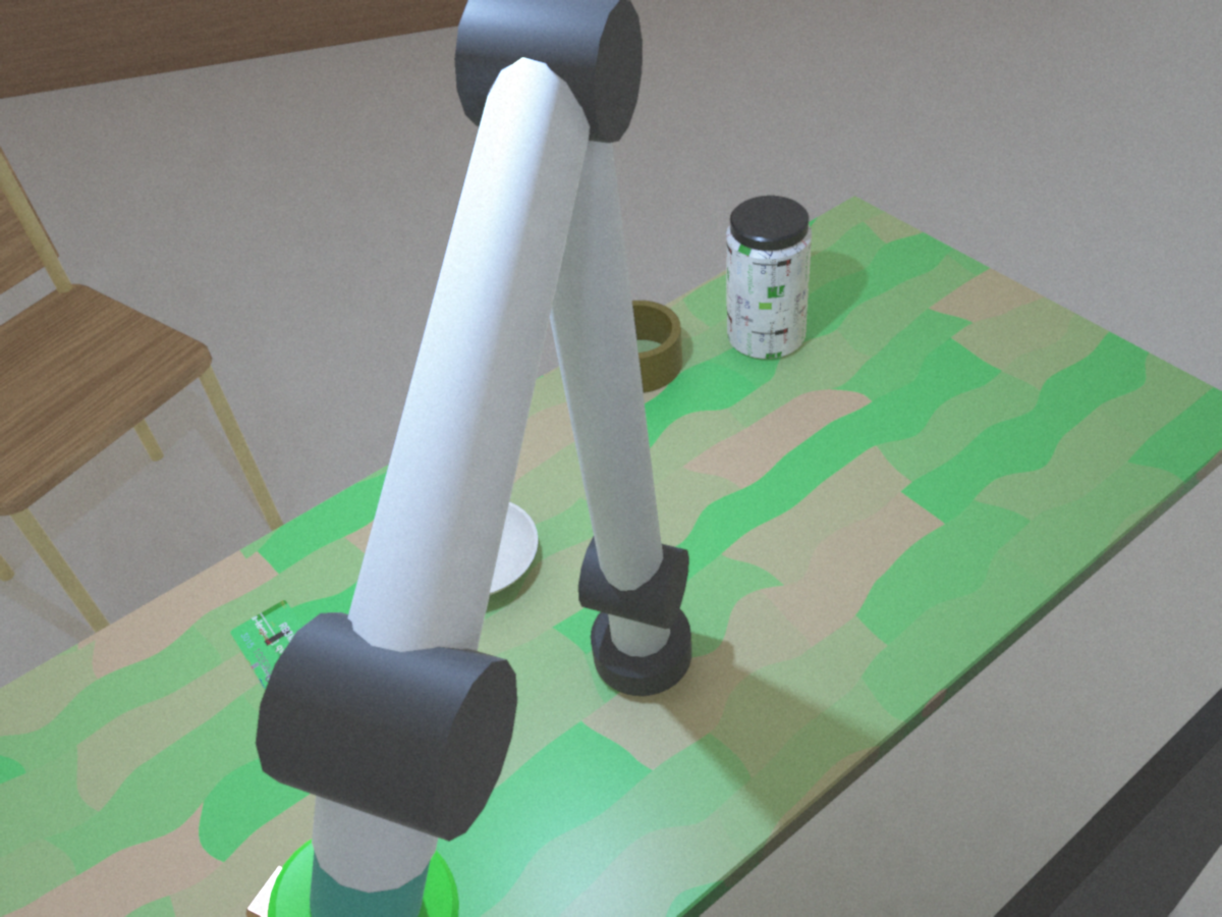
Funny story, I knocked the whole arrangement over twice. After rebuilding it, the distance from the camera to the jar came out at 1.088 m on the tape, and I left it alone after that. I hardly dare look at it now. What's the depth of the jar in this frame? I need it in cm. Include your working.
Distance ≈ 108.8 cm (your figure)
There's nothing to calculate: the depth is 108.8 cm.
